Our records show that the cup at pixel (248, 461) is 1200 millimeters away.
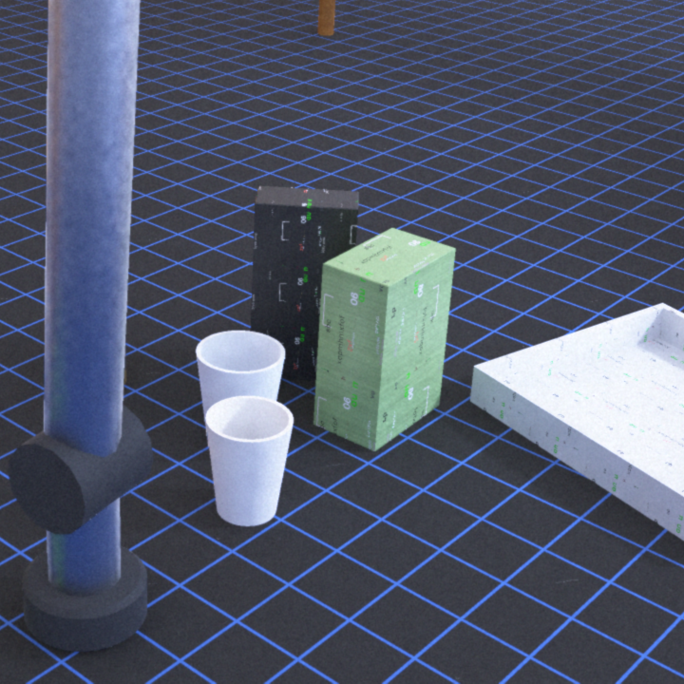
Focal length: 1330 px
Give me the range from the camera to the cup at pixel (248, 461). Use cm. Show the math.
Depth = 120.0 cm, as given
There's nothing to calculate: the depth is 120.0 cm.
